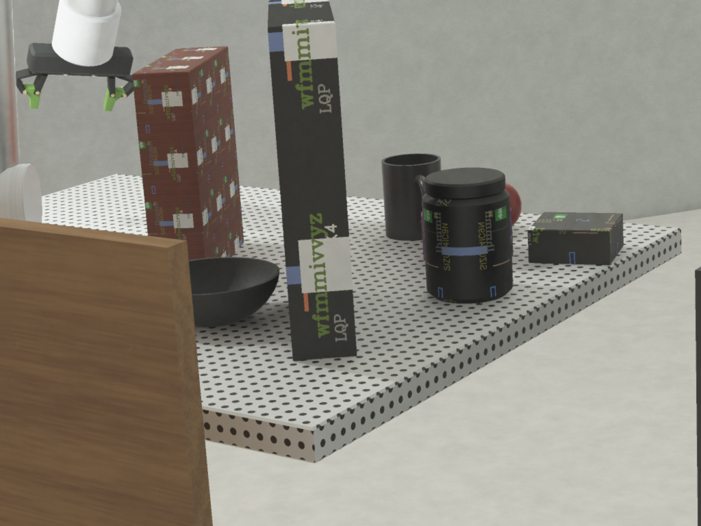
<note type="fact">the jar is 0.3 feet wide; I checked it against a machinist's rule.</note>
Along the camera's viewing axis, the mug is 6.7 feet out.
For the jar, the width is 0.3 feet.
